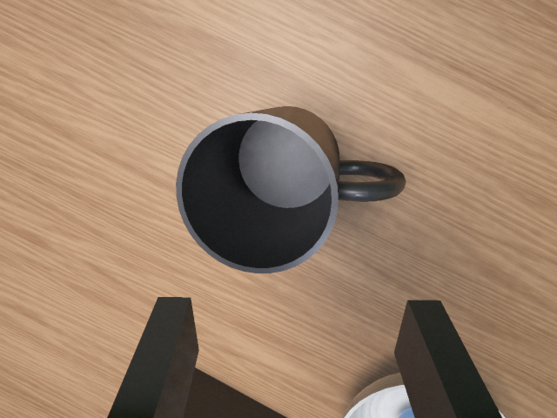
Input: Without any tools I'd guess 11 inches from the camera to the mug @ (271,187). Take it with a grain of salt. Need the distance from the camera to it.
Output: 10.8 inches
